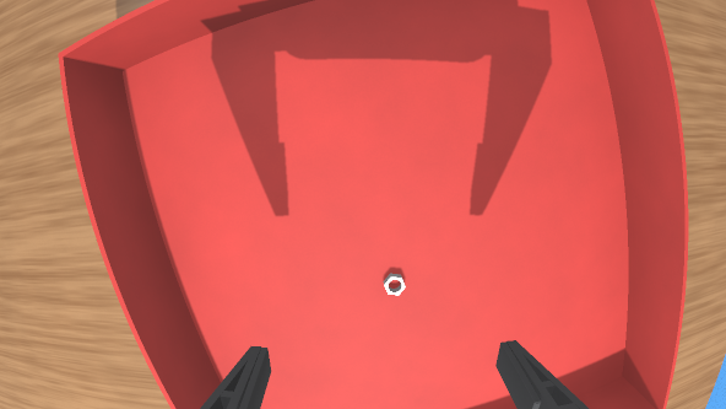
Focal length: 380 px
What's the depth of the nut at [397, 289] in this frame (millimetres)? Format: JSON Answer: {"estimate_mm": 188}
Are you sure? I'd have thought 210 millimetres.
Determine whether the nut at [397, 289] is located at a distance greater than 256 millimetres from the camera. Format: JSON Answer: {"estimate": false}
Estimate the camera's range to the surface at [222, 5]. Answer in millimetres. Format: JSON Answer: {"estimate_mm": 140}
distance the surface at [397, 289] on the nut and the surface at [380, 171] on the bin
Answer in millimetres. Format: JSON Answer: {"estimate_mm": 60}
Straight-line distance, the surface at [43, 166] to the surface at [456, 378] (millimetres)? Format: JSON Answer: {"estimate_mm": 289}
